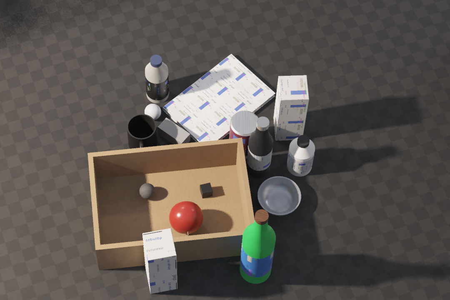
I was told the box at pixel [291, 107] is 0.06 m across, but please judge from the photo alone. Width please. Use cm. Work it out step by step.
Distance from the camera ≈ 290.7 cm
Opposite edges: (275, 106), (306, 110)
Size in pixels = √((306 − 275)² + (110 − 106)²) = 31 px
Focal length ≈ 1180 px
Physical size = distance from the camera × size in pixels / focal length = 290.7 × 31 / 1180 = 7.6 cm
